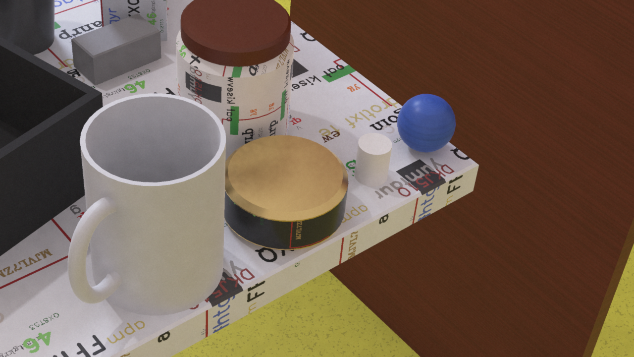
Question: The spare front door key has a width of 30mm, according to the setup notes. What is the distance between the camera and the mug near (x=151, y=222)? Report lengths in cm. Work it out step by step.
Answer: Physical size ≈ 8.1 cm
Edge pixels: (86, 202), (224, 206)
Size in the image = √((224 − 86)² + (206 − 202)²) = 138 px
Focal length ≈ 1090 px
Depth = focal length × physical size / size in the image = 1090 × 8.1 / 138 = 64.0 cm
